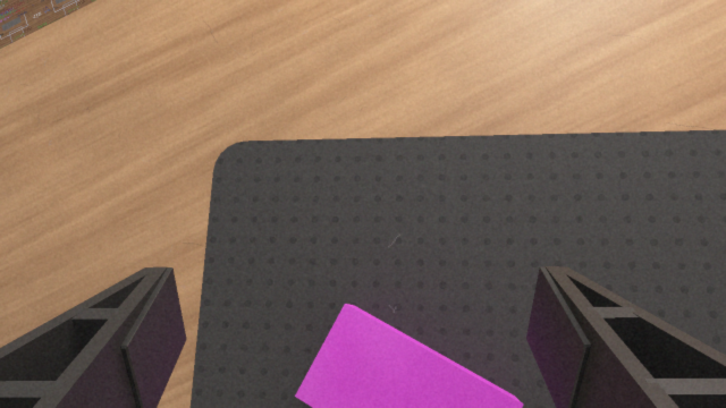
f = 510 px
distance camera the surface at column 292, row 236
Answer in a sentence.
The camera is separated from the surface at column 292, row 236 by 8.4 inches.
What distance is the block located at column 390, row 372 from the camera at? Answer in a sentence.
The depth at the block located at column 390, row 372 is 6.9 inches.
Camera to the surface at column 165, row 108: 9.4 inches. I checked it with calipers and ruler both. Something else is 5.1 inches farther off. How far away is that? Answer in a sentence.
That comes to 14.5 inches.
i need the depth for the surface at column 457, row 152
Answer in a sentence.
The surface at column 457, row 152 has a depth from the camera of 8.4 inches.
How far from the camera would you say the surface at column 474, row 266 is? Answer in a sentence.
The camera is separated from the surface at column 474, row 266 by 8 inches.
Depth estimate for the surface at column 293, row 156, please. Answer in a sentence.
Relative to the camera, the surface at column 293, row 156 sits at a depth of 8.8 inches.
